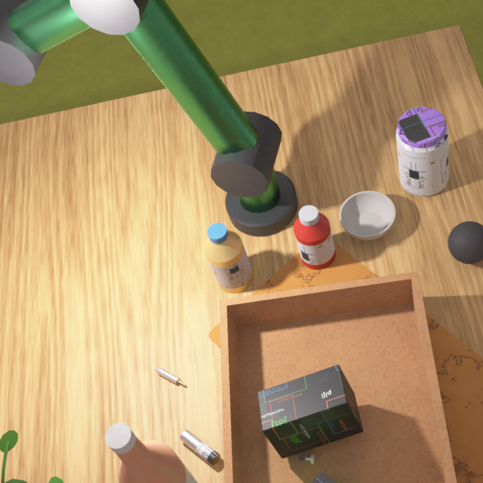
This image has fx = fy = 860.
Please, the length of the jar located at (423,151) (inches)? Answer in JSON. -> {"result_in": 6}
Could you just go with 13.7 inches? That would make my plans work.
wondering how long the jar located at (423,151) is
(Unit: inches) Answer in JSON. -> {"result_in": 6}
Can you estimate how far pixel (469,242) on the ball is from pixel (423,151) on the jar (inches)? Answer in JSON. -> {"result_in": 6.3}
